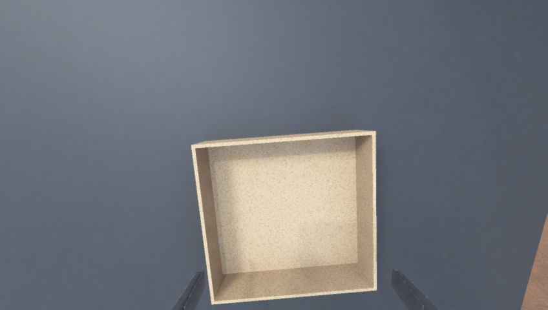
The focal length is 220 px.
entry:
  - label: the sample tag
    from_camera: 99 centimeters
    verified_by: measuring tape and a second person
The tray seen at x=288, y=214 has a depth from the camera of 20.1 centimeters.
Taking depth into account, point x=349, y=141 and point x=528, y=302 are 57 centimeters apart.
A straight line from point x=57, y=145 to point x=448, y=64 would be 34.5 centimeters long.
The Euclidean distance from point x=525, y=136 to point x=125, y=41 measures 35.9 centimeters.
